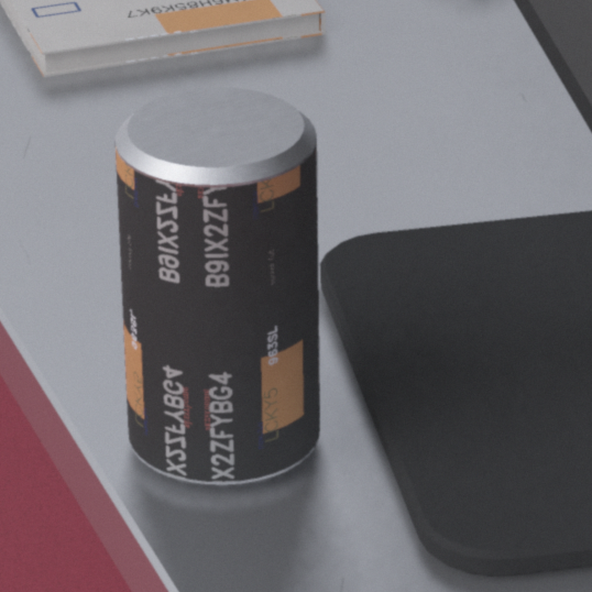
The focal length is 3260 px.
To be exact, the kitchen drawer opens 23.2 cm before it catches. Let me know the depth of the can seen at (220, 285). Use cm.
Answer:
105.7
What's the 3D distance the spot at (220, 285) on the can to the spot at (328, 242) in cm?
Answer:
19.5
